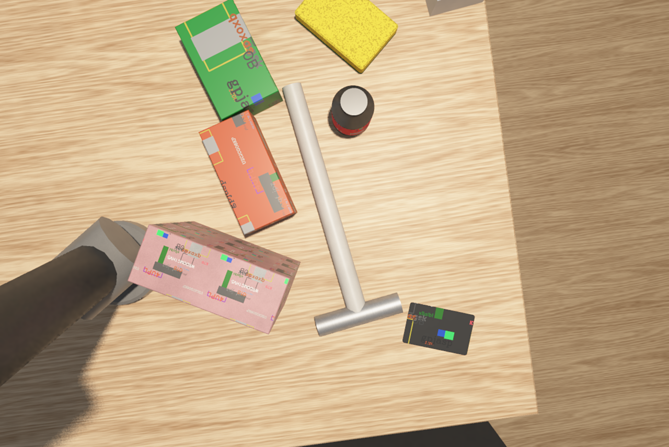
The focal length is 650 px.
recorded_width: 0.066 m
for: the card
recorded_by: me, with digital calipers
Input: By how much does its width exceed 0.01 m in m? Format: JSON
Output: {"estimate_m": 0.056}
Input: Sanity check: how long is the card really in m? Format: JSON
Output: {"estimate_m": 0.106}
